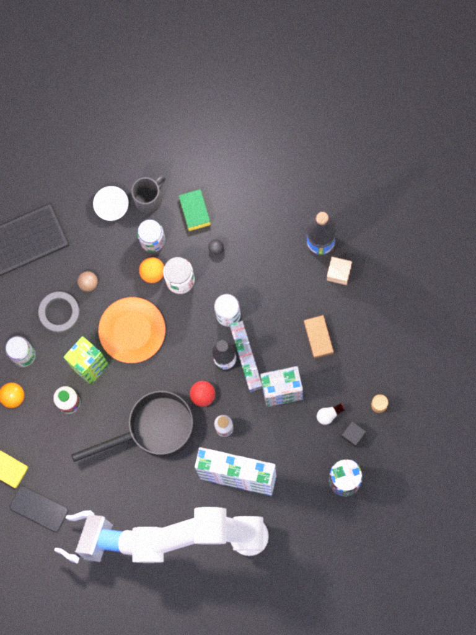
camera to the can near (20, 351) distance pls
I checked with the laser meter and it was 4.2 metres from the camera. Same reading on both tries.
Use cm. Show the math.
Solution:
Distance from the camera ≈ 420.0 cm (from the question)
There's nothing to calculate: the depth is 420.0 cm.
